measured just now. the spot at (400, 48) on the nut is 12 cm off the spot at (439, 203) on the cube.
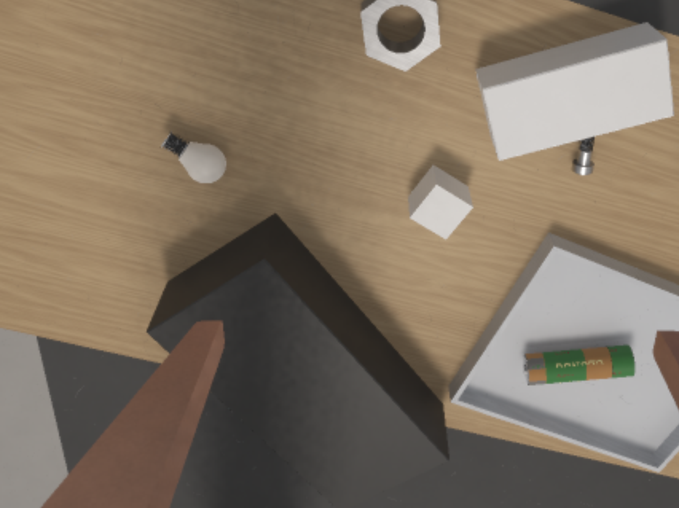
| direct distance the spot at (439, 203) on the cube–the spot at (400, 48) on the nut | 12 cm |
